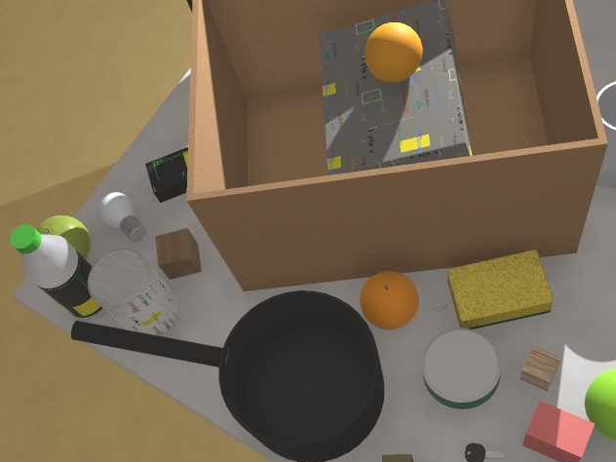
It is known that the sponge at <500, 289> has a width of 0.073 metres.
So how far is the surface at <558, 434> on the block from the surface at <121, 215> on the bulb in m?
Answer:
0.591
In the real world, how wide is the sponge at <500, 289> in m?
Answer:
0.073
